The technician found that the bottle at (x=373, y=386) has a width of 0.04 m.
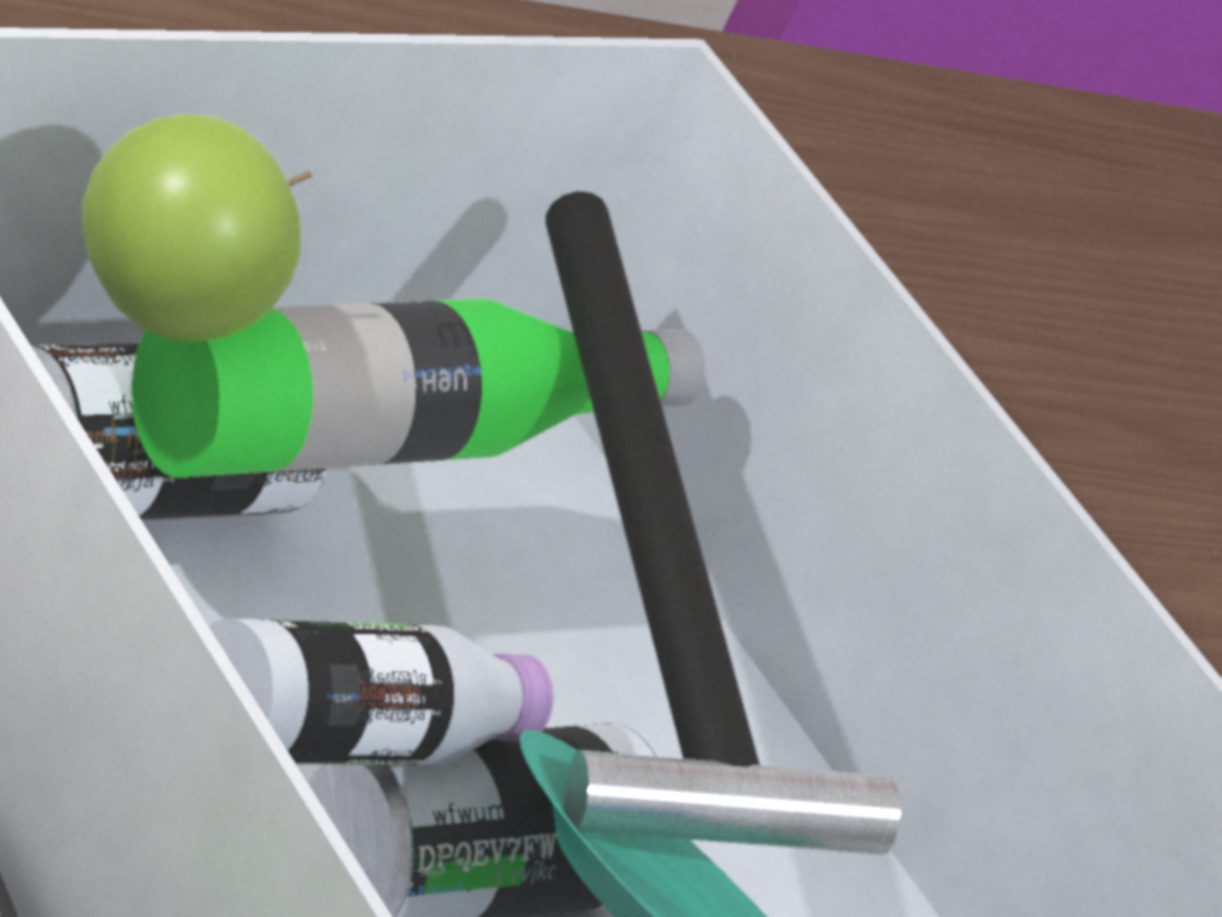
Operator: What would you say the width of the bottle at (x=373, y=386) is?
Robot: I'll go with the given 0.04 m.
